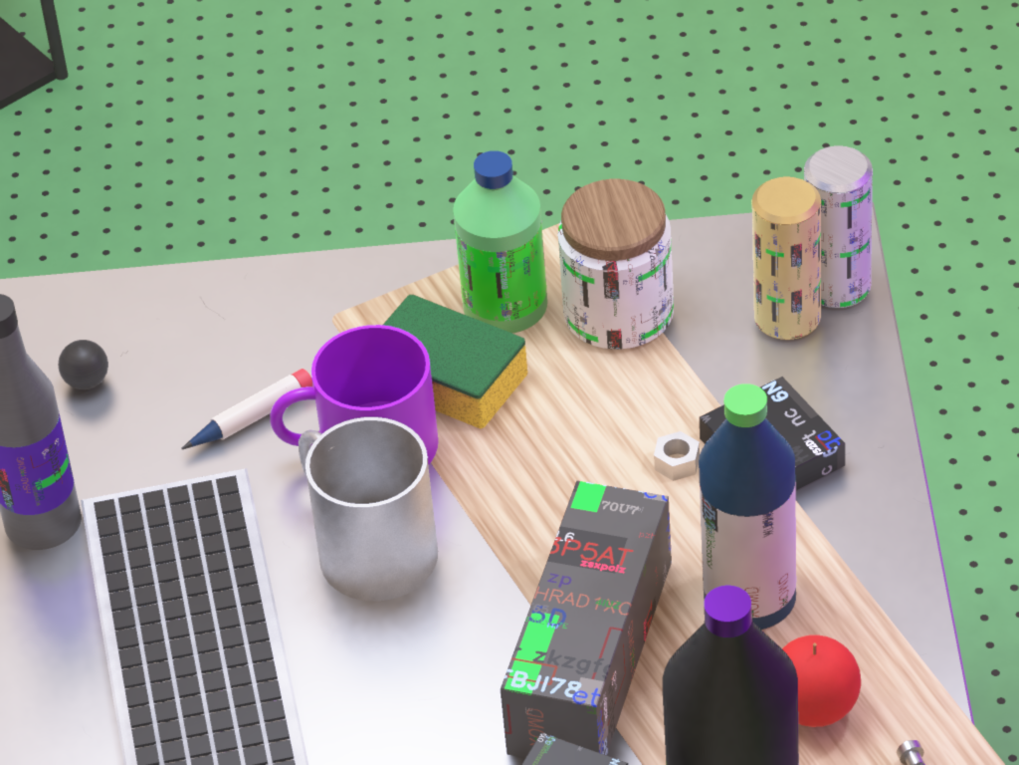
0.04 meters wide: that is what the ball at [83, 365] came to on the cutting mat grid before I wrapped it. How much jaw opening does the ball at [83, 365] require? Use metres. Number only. 0.04
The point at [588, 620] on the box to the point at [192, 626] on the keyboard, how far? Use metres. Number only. 0.31
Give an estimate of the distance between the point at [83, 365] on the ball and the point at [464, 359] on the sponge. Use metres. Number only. 0.31
